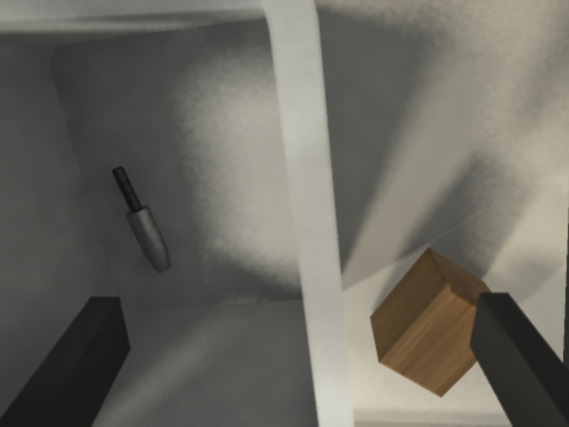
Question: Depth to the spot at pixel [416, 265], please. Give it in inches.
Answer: Roughly 5.3 inches

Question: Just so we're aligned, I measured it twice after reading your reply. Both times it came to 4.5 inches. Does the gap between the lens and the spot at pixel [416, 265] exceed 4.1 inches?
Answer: Yes

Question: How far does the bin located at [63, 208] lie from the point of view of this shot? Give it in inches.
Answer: Roughly 4.1 inches

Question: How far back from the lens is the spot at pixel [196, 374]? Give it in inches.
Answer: Roughly 3.8 inches

